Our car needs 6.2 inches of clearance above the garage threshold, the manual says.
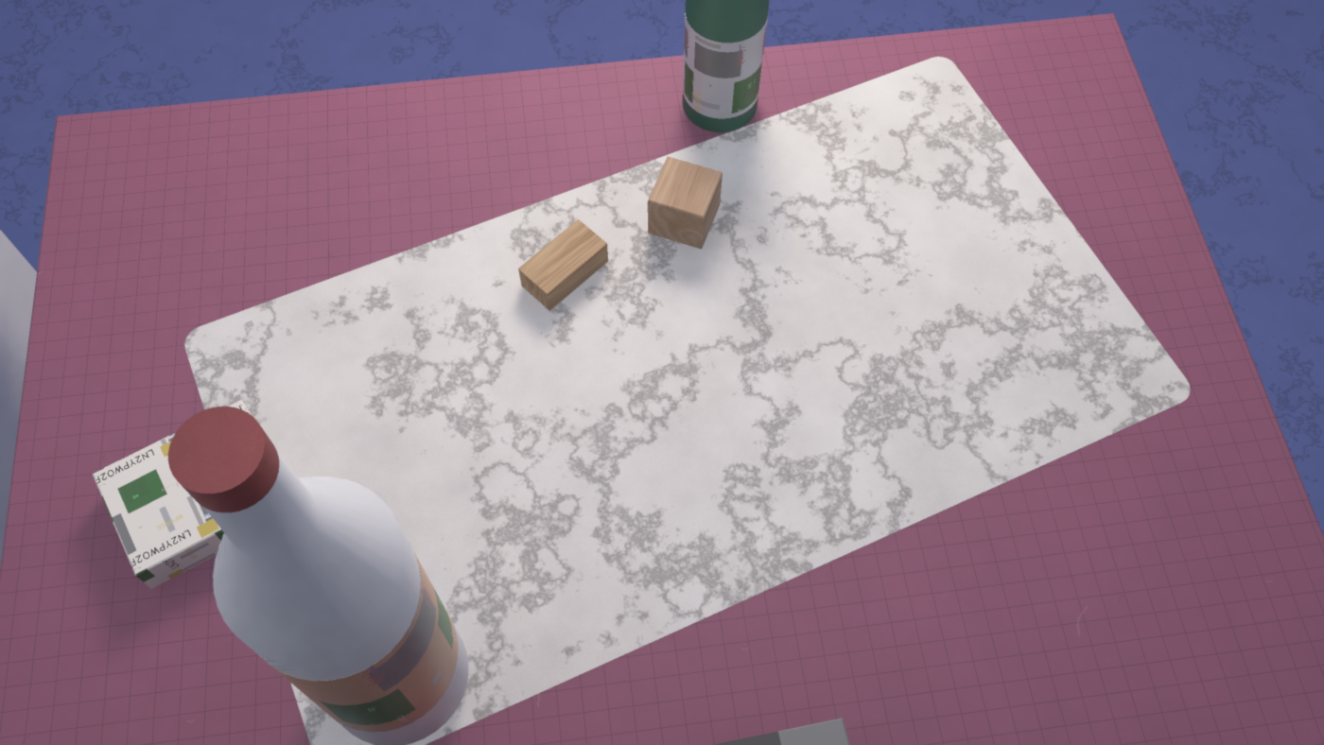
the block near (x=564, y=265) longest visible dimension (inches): 2.2
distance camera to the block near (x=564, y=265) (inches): 29.2
